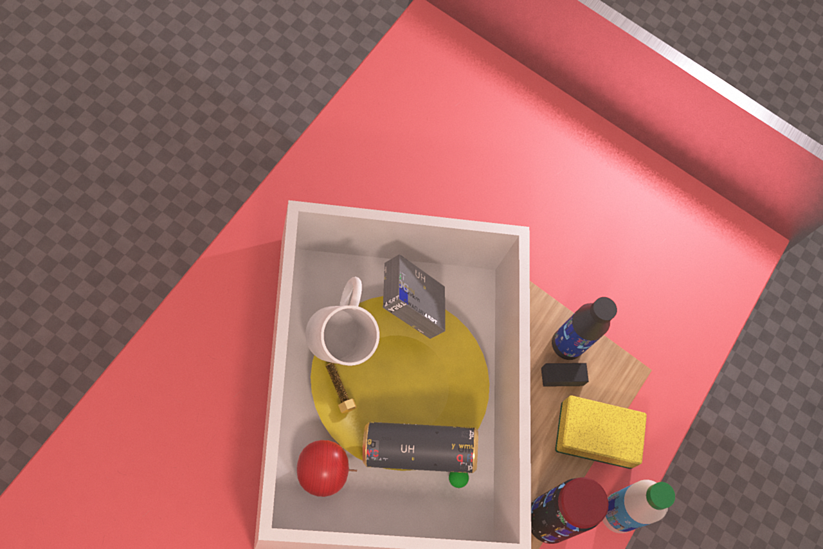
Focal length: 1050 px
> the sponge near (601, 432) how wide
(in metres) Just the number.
0.07
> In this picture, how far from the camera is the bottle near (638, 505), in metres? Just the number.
1.22
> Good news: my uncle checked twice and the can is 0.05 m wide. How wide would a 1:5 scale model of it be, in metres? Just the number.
0.01
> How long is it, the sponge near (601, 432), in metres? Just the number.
0.11
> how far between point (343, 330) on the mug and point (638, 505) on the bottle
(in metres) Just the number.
0.4
